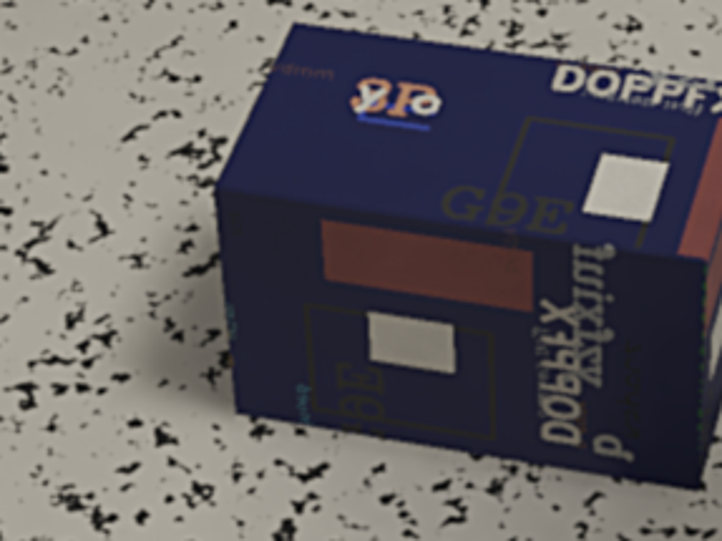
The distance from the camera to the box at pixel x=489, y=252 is 714 mm.
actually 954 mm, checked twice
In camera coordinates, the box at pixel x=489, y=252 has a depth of 954 mm.
